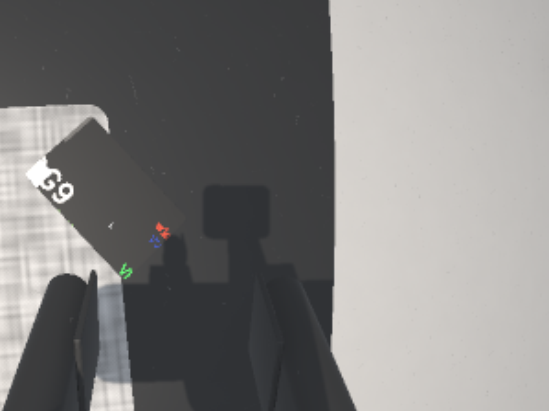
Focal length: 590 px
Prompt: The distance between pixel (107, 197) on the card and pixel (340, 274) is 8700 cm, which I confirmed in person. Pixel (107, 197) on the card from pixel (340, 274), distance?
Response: I think there's been a mix-up: it looks like 88.1 cm, not 8700 cm.

